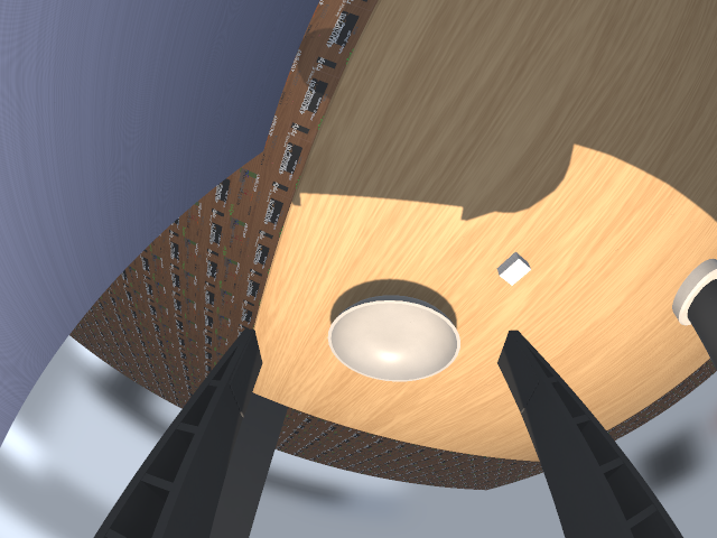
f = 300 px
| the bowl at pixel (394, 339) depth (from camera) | 29 centimeters |
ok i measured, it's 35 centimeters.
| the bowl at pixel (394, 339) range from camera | 35 centimeters |
